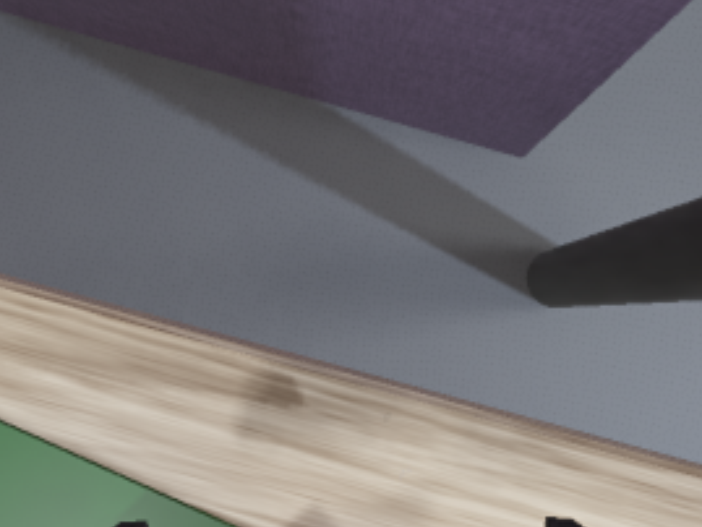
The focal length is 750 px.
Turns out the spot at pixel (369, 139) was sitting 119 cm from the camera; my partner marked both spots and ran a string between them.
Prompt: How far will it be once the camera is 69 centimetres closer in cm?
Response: 50

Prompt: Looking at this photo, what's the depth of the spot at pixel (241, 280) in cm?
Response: 117.3

